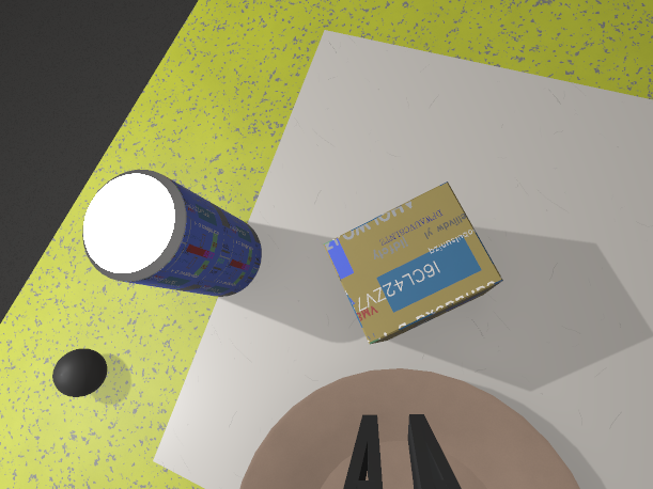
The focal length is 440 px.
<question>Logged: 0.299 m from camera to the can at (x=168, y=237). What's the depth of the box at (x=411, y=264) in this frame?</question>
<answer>around 0.287 m</answer>
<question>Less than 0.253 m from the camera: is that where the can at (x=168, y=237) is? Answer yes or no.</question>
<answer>no</answer>
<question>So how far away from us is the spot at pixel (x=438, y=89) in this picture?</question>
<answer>around 0.43 m</answer>
